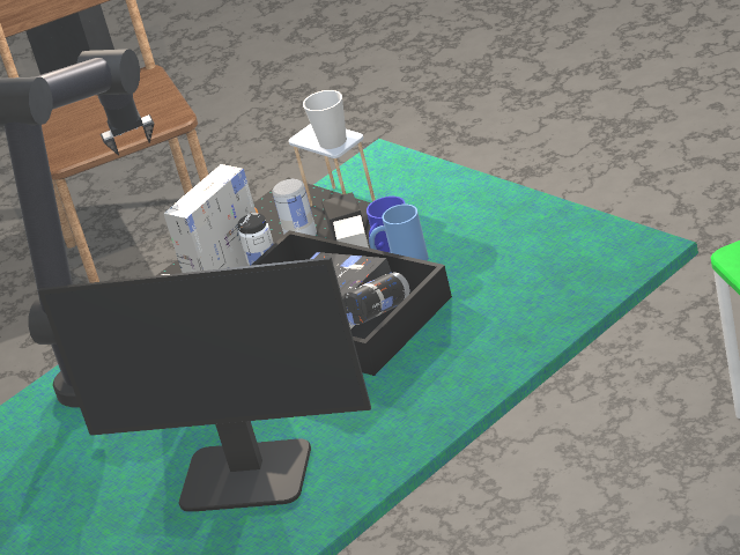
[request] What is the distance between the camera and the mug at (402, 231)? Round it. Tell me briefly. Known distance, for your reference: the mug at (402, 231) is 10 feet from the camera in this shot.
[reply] 10 feet, as you mentioned.
